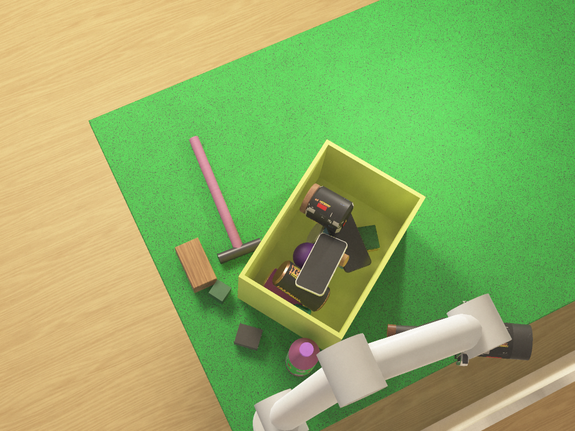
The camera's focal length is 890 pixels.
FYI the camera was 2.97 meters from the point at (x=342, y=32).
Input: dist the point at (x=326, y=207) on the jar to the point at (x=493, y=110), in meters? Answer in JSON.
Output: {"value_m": 0.78}
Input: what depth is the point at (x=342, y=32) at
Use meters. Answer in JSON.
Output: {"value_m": 2.97}
